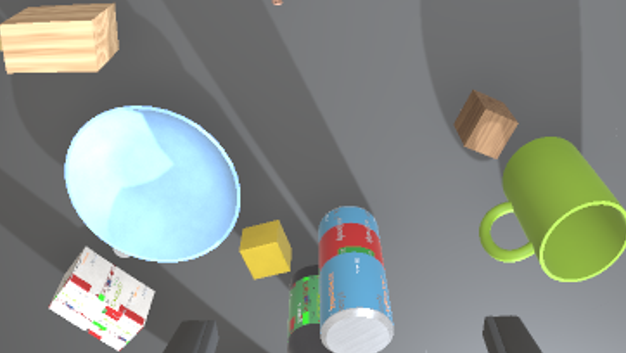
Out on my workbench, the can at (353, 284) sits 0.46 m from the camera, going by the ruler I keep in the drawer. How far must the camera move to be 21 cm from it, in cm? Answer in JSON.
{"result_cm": 25}
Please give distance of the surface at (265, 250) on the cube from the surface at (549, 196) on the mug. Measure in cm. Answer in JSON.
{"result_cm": 27.3}
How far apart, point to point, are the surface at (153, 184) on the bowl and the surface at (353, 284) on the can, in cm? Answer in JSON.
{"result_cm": 22.9}
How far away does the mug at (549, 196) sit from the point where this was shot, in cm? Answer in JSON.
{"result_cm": 45.7}
